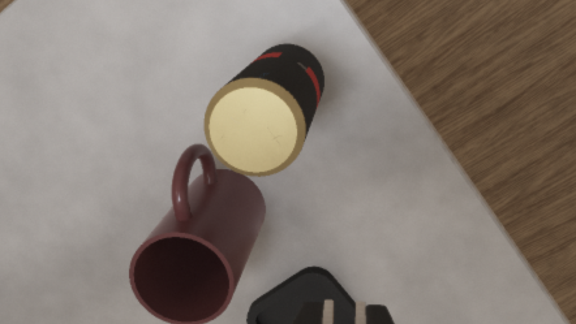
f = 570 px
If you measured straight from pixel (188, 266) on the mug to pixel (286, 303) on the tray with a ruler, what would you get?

Estimated: 99 millimetres.

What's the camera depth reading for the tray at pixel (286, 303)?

Estimated at 478 millimetres.

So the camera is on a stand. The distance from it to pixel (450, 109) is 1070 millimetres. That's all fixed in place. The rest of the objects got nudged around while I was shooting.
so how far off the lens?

According to the information above, 1070 millimetres.

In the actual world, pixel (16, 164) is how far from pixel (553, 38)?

I get 902 millimetres.

